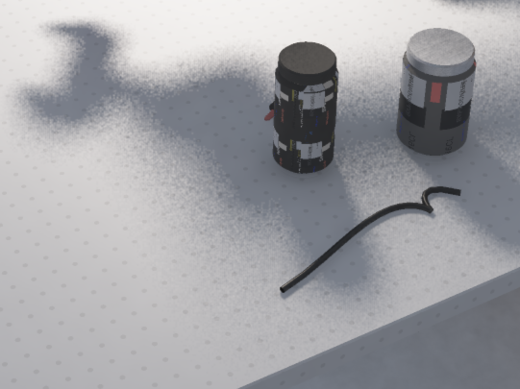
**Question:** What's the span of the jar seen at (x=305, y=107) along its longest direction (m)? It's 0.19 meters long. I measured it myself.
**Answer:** 0.19 m

